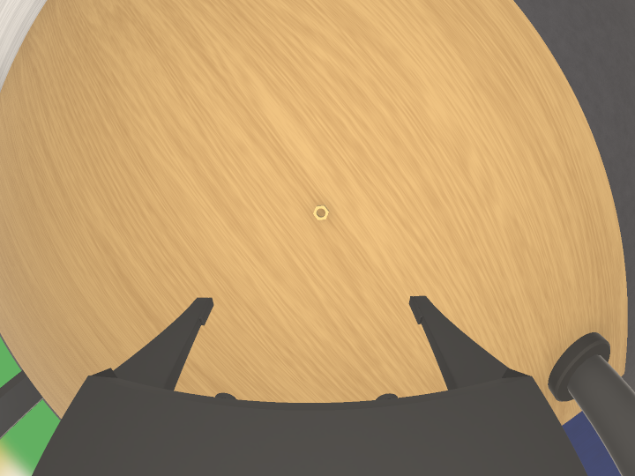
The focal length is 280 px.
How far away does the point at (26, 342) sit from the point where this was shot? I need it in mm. Roughly 351 mm.
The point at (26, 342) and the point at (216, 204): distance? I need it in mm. roughly 643 mm
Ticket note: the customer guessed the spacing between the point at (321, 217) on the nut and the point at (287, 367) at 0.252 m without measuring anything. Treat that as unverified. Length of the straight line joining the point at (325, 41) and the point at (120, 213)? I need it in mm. approx 233 mm
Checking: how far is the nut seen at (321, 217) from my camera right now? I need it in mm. Roughly 196 mm from the viewpoint.
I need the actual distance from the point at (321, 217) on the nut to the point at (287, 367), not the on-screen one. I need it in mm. 144 mm or so.
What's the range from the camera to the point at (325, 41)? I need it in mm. Depth: 166 mm.
